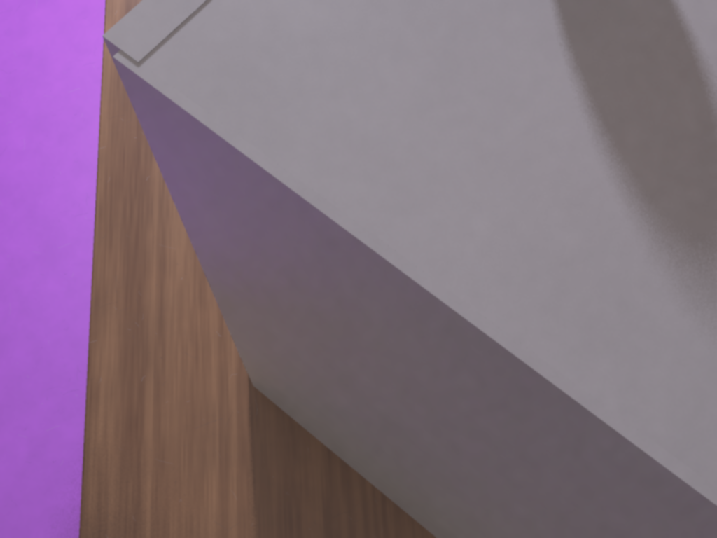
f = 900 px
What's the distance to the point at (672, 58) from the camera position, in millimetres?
292 mm.
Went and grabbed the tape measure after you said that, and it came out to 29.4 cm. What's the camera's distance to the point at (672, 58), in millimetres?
294 mm.
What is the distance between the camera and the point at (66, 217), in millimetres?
1648 mm.
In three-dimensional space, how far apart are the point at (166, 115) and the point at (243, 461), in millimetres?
388 mm.
